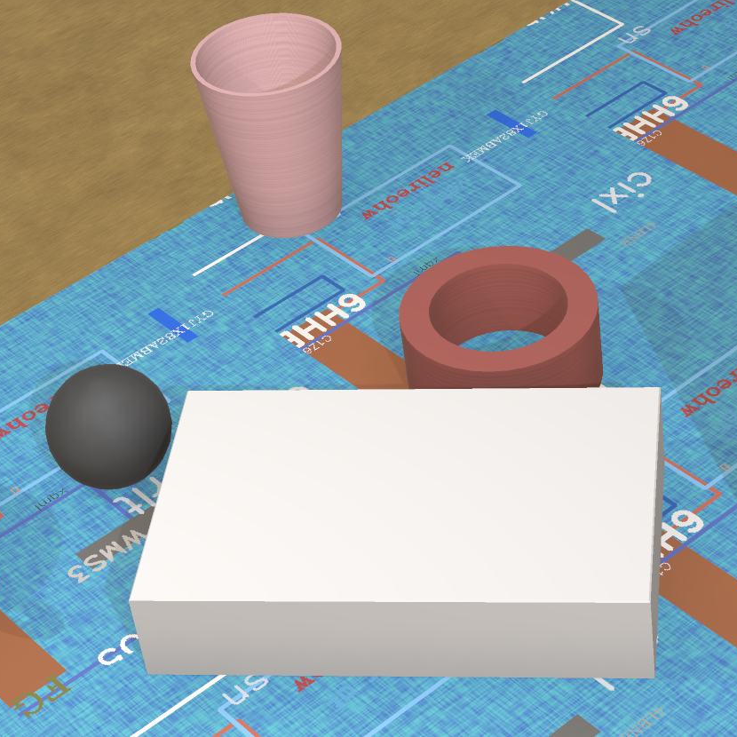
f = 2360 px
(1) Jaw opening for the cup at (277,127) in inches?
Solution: 3
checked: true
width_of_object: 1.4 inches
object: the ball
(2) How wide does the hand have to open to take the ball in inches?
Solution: 1.4
